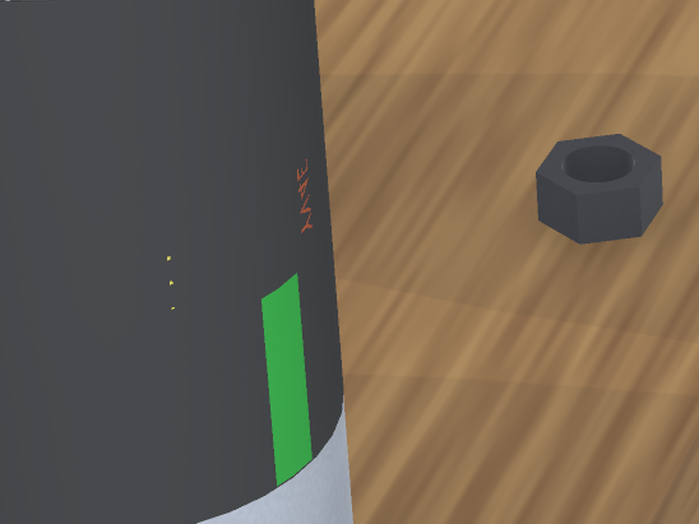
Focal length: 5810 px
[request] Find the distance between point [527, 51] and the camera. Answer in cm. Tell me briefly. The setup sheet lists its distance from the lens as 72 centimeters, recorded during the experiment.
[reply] 72 centimeters, going by the figure you gave.
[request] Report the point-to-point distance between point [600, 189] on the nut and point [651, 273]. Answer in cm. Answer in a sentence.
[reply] I get 1.2 centimeters.
